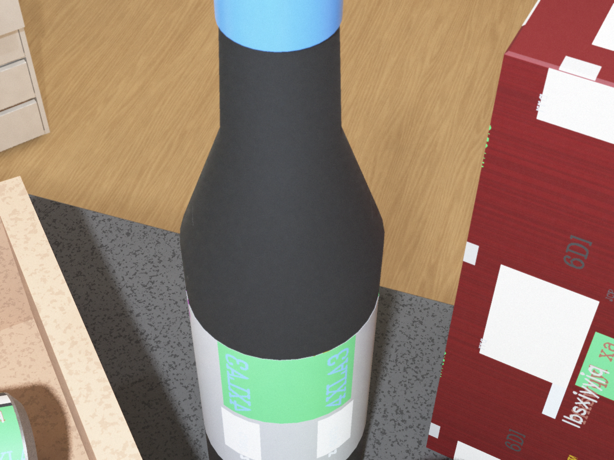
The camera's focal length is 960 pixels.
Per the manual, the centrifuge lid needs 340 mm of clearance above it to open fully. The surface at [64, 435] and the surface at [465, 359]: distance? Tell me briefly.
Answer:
Estimated: 166 mm.
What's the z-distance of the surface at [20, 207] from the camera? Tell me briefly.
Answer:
It's 373 mm away.
